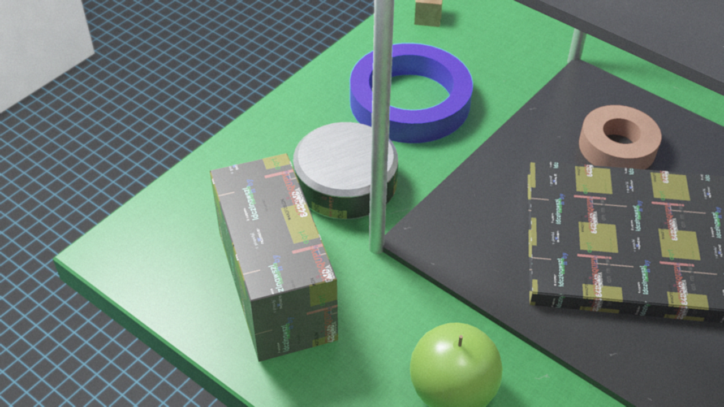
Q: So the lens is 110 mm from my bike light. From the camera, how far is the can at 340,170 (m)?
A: 0.739 m
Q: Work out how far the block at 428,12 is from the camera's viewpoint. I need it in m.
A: 0.912 m
